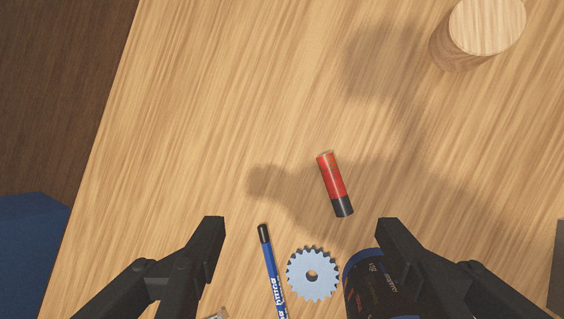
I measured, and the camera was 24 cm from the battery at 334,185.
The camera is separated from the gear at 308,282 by 25.4 cm.
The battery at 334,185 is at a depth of 24 cm.
